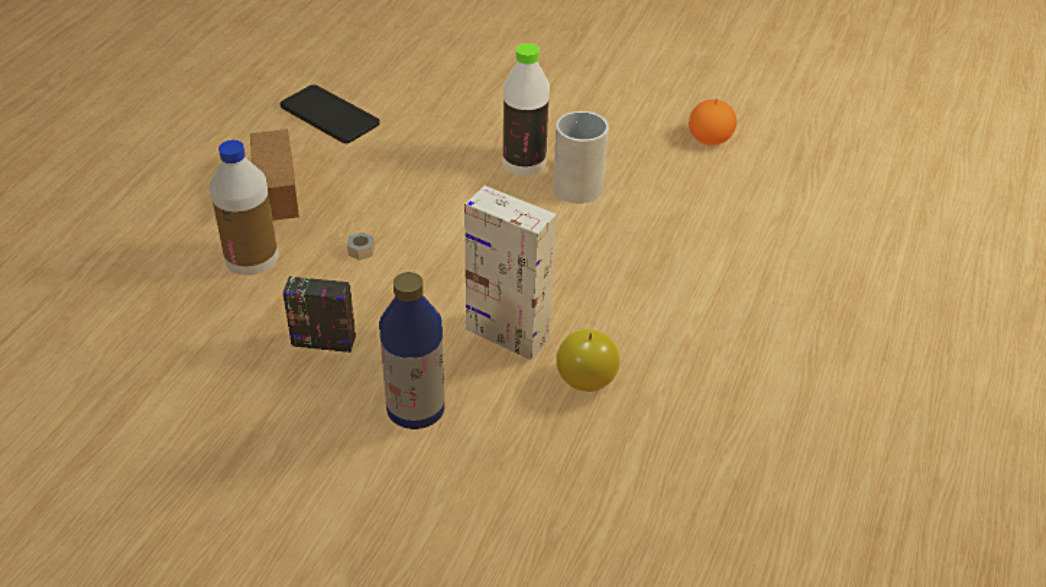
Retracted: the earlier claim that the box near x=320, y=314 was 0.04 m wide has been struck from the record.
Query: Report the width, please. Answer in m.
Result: 0.08 m
